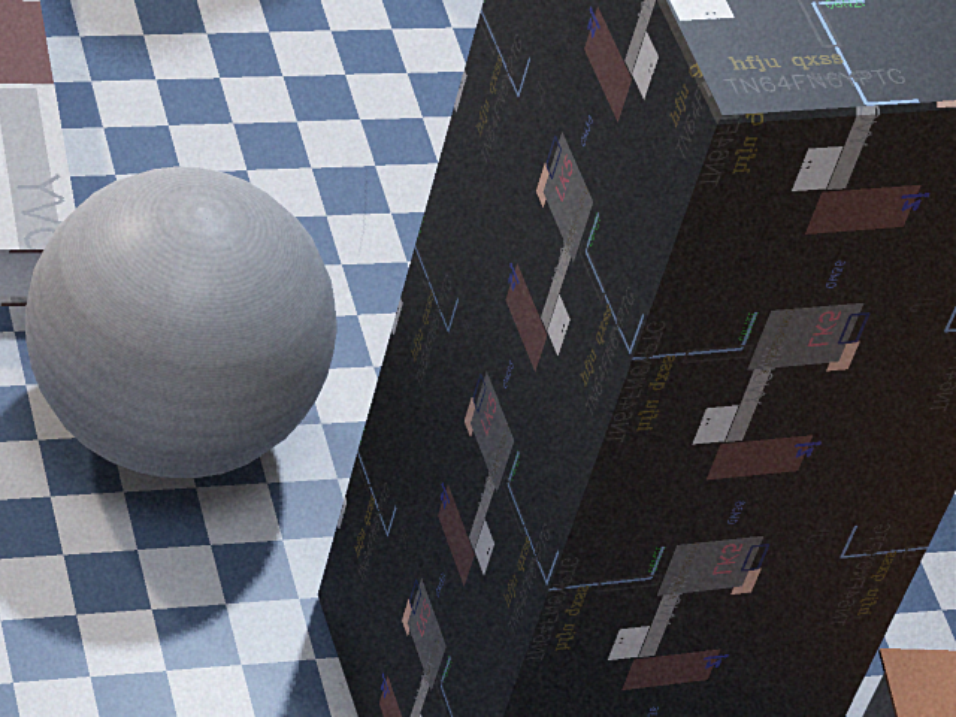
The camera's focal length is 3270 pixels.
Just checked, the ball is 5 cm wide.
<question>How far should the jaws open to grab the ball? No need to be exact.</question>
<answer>5 cm</answer>
